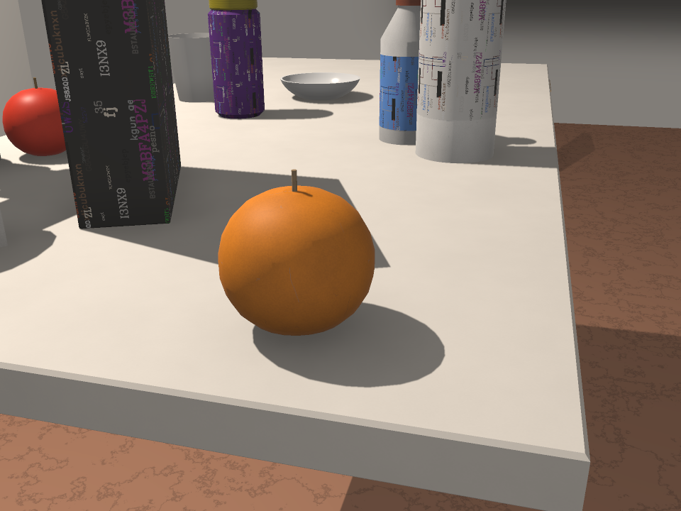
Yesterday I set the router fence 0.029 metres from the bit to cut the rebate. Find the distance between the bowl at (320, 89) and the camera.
about 0.919 metres
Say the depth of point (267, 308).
about 0.302 metres
